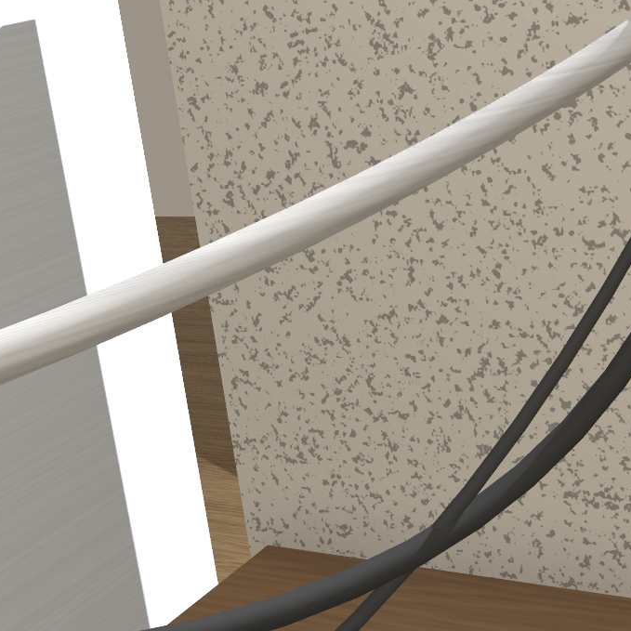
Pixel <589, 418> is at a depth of 32.3 cm.
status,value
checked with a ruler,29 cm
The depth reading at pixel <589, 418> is 29 cm.
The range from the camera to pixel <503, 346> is 55.7 cm.
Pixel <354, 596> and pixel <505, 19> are 30.9 cm apart.
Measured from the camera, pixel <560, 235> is 53 cm away.
